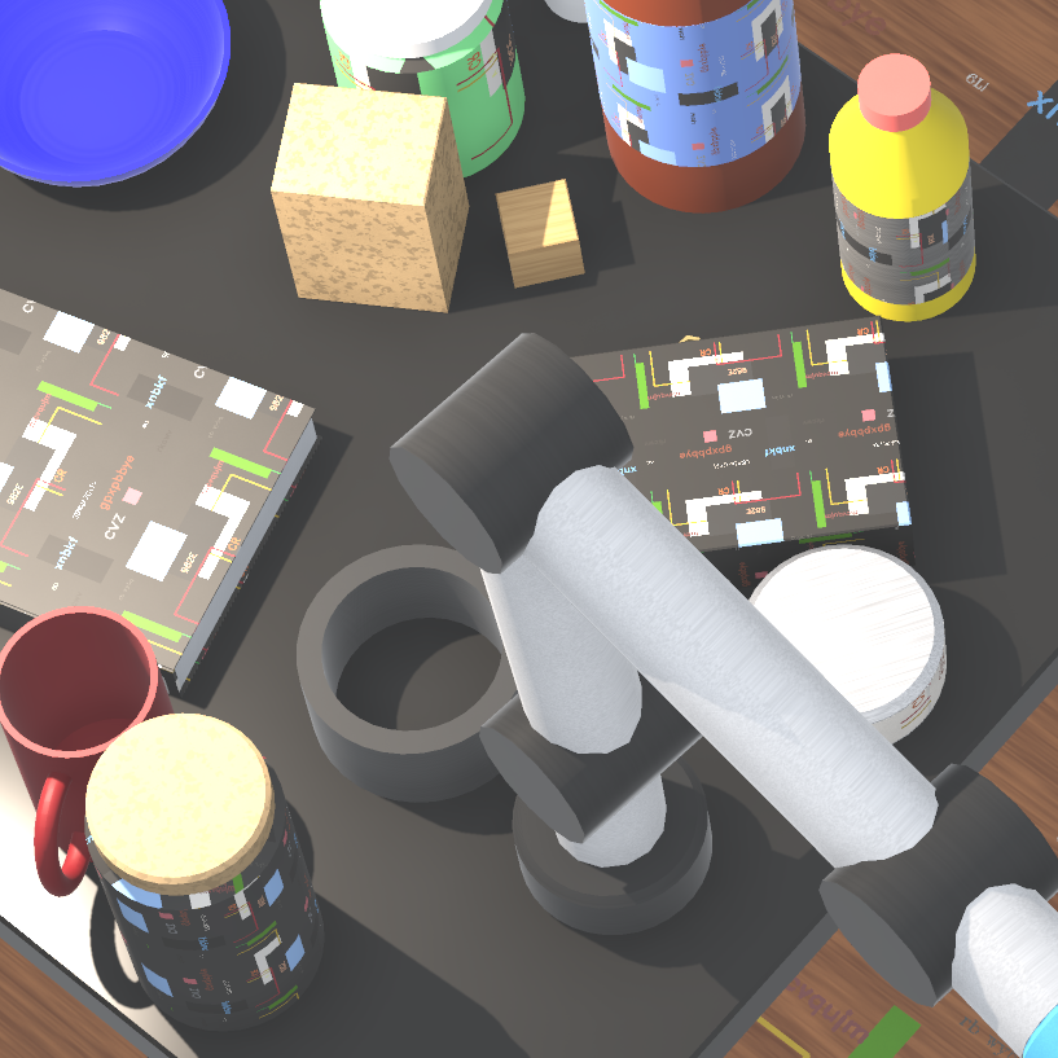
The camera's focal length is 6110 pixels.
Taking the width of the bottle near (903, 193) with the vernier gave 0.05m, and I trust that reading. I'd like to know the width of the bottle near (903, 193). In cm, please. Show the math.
Physical size = 5.0 cm (from the question)
There's nothing to calculate: the width is 5.0 cm.
